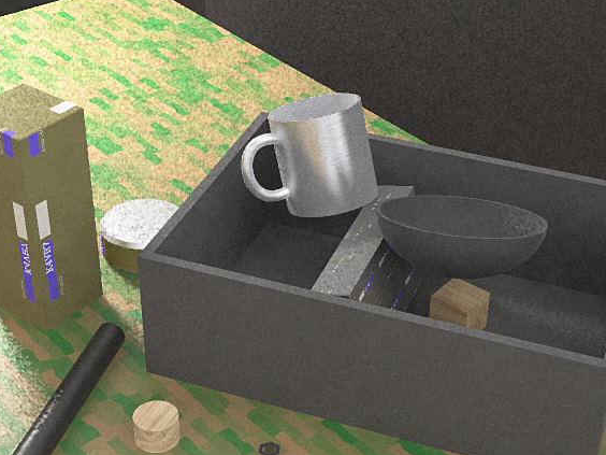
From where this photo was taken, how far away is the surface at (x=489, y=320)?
Approximately 111.3 centimeters.
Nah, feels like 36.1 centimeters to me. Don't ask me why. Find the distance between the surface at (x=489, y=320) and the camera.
111.3 centimeters or so.
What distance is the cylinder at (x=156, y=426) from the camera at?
It's roughly 96.1 centimeters from the lens.
